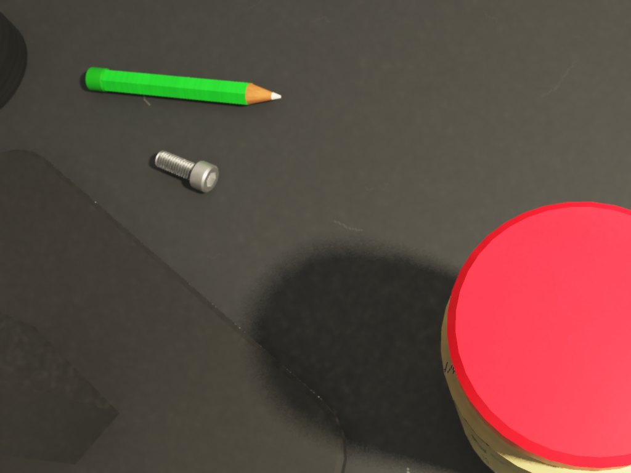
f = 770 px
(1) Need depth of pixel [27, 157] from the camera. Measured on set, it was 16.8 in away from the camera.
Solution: 16.8 in
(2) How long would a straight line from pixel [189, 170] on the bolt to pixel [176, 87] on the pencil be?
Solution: 2 in
